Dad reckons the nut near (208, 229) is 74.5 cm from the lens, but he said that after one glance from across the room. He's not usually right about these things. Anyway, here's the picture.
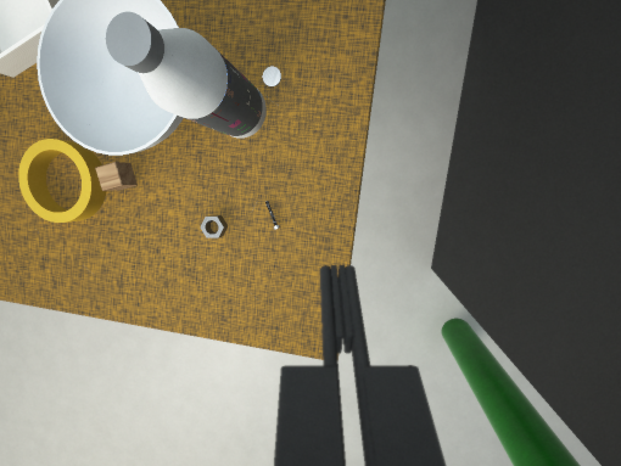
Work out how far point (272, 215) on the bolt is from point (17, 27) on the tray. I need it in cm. about 39.1 cm
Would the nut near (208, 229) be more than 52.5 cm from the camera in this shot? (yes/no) no
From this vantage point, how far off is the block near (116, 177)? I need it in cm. about 37.2 cm
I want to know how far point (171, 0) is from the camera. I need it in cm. about 36.1 cm
